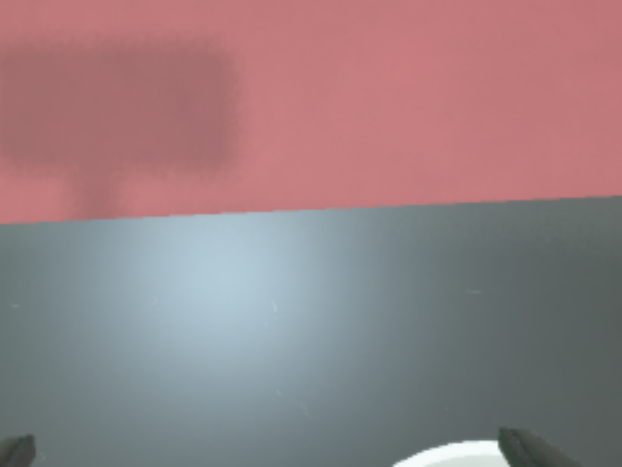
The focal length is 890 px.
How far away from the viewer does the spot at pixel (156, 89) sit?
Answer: around 0.342 metres
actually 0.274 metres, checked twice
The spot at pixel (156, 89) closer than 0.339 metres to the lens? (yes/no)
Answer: yes
